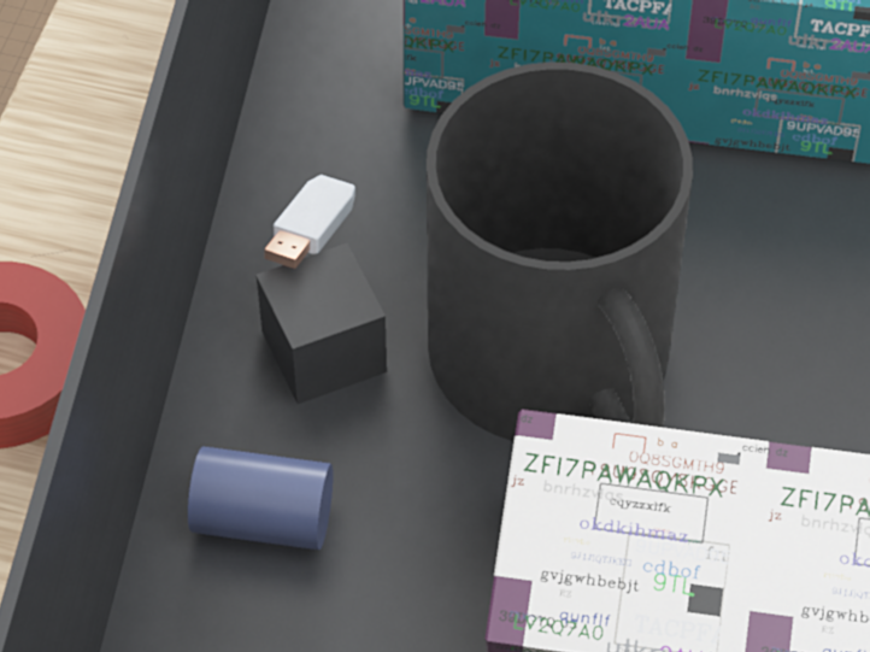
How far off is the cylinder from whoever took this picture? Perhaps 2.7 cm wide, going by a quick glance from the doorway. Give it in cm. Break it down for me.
True span ≈ 2.8 cm
Edge pixels: (254, 541), (266, 456)
Apparent span = √((266 − 254)² + (541 − 456)²) = 86 px
Focal length ≈ 2560 px
Depth = focal length × true span / apparent span = 2560 × 2.8 / 86 = 83.3 cm
